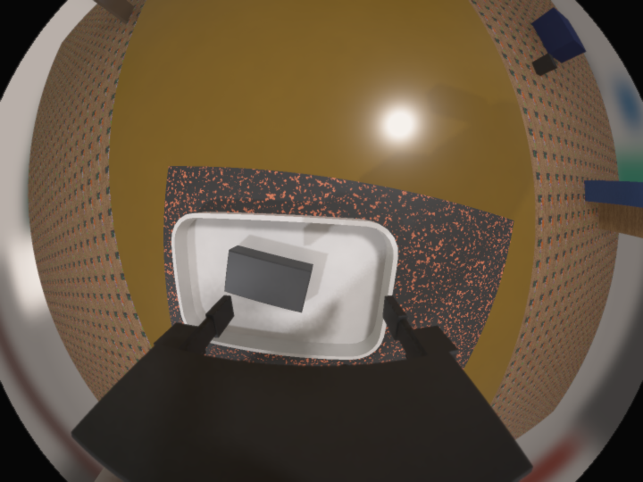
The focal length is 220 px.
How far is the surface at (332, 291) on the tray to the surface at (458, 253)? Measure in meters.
~0.142 meters

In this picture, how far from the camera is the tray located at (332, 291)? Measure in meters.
~0.209 meters

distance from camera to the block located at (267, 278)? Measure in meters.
~0.183 meters

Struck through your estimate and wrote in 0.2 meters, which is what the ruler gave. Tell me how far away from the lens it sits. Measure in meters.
0.2 meters

